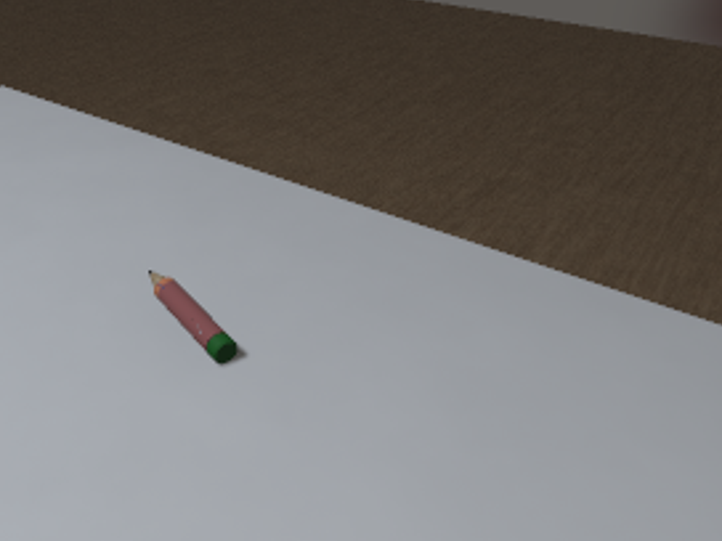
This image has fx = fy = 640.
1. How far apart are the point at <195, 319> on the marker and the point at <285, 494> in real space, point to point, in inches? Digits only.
5
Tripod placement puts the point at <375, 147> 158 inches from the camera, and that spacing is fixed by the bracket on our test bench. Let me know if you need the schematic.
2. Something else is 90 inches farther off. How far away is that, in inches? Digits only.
248
